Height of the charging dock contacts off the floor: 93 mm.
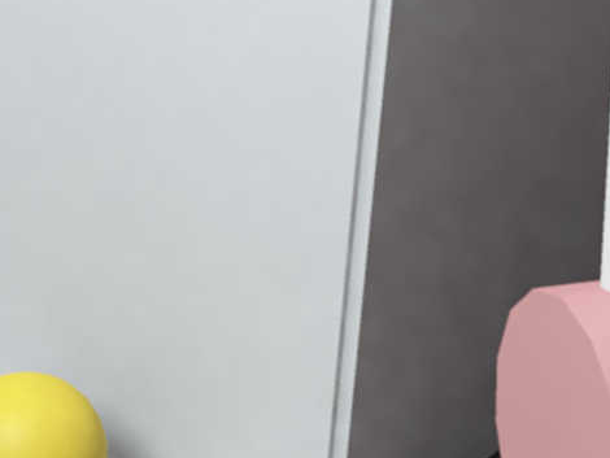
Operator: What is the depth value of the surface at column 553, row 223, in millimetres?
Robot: 1039
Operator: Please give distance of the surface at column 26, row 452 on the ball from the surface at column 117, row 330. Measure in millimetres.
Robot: 77
